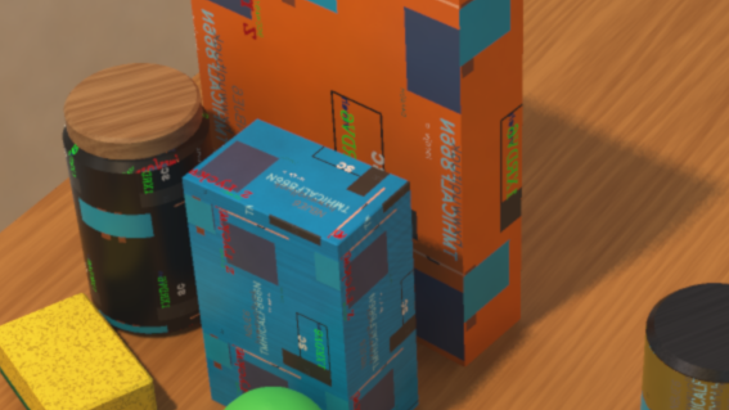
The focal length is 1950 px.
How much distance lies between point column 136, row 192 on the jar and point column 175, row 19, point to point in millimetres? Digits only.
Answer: 656
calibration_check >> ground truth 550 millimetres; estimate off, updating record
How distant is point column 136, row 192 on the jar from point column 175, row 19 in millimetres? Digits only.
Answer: 550
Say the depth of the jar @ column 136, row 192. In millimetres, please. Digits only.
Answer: 905
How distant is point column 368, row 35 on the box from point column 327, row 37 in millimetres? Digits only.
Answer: 27
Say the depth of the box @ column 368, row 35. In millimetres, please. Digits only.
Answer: 858
